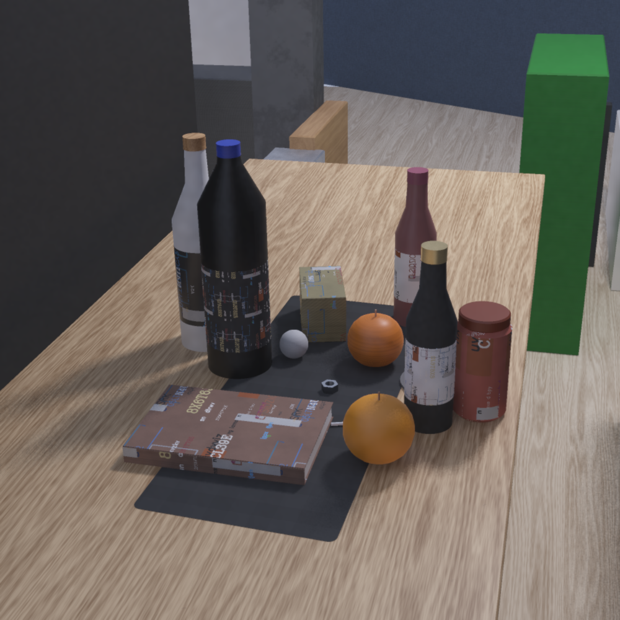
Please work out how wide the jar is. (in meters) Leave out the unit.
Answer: 0.063
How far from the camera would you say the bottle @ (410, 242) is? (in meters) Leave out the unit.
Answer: 1.382
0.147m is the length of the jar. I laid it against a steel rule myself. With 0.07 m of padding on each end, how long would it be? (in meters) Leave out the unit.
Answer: 0.287
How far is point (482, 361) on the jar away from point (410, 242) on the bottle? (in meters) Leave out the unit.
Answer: 0.284
